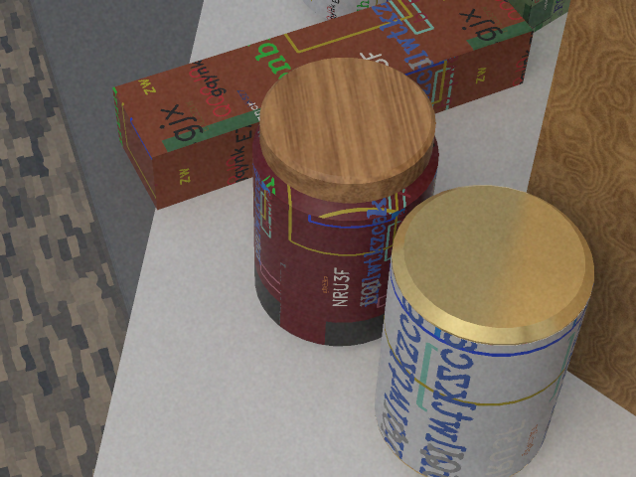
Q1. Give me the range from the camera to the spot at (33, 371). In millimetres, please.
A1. ~1514 mm

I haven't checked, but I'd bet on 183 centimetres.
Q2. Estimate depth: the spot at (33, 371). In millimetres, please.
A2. ~1514 mm

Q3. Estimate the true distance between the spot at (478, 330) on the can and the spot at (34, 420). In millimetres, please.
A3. ~1105 mm

